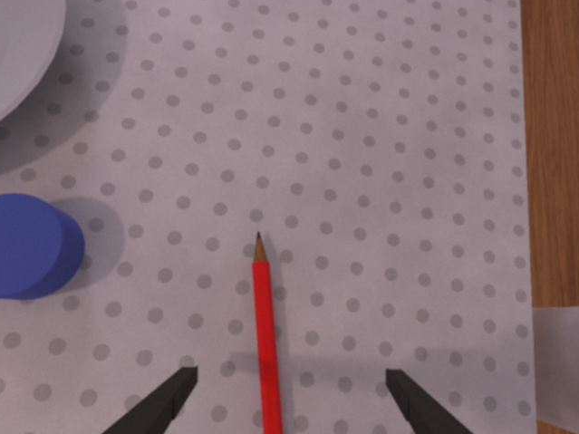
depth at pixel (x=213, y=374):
0.163 metres
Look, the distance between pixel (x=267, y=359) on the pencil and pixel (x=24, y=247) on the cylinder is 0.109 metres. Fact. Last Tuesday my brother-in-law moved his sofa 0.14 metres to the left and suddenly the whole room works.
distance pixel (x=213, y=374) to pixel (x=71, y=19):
0.201 metres
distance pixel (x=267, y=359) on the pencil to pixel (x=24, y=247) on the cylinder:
0.109 metres
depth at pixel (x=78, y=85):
0.185 metres
